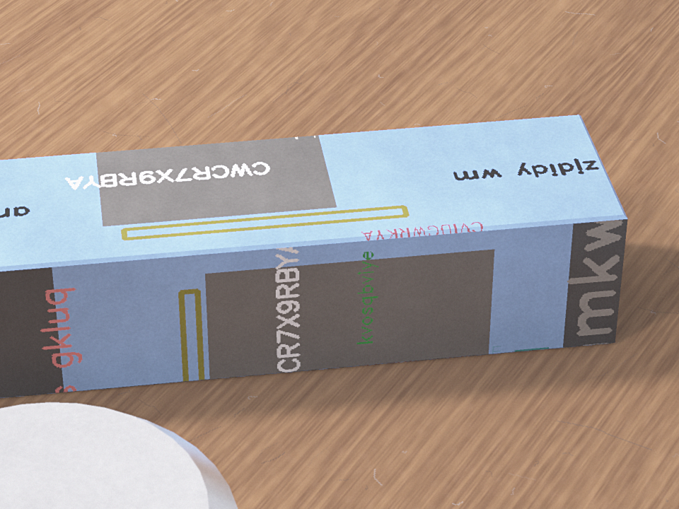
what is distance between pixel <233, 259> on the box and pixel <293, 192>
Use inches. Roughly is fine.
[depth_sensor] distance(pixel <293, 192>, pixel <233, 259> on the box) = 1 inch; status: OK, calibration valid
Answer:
No need to estimate: it's 1 inch.
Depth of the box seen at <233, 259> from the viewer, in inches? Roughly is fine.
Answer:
The camera is 18 inches from the box seen at <233, 259>.
